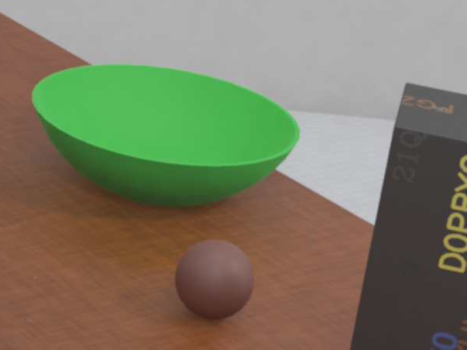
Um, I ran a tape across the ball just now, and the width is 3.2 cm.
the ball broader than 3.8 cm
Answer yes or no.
No.
